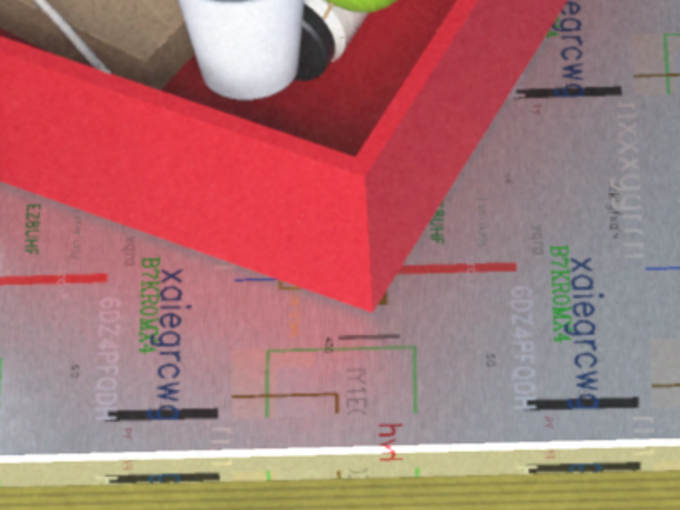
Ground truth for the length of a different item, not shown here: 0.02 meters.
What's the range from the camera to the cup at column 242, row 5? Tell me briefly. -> Approximately 2.68 meters.
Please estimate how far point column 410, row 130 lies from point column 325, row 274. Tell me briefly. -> About 0.1 meters apart.
